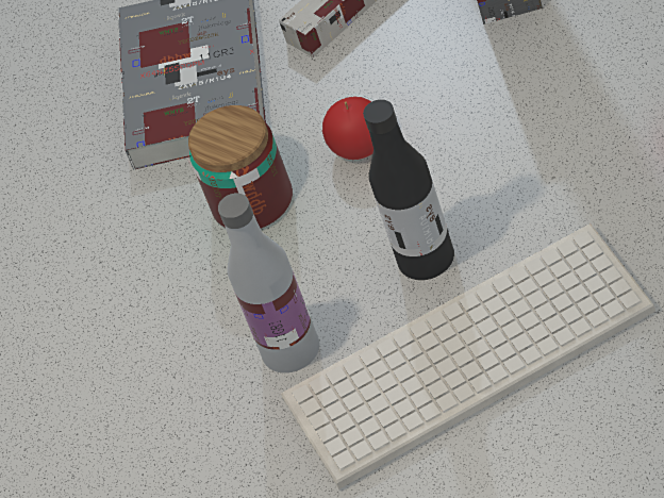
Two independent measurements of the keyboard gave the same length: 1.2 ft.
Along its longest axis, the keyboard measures 1.2 ft.
